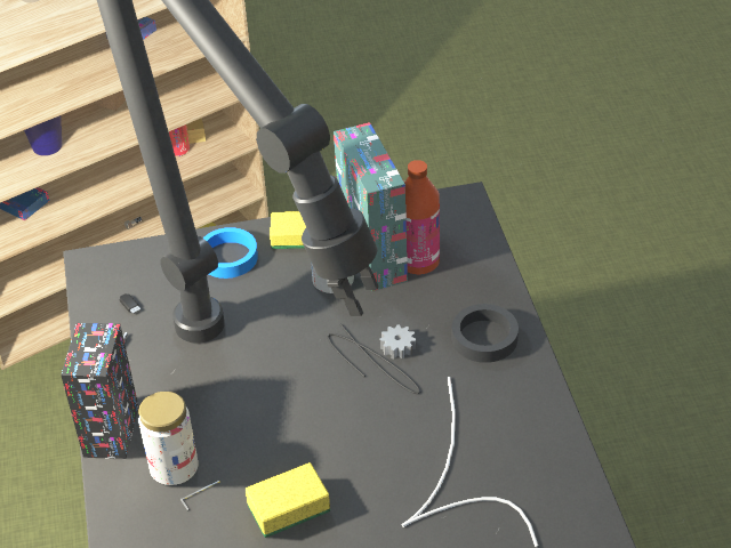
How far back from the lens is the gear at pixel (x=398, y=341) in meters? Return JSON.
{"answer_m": 2.17}
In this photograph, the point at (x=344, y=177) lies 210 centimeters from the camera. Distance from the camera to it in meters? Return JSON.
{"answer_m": 2.1}
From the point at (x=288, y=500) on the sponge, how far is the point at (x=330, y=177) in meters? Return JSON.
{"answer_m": 0.45}
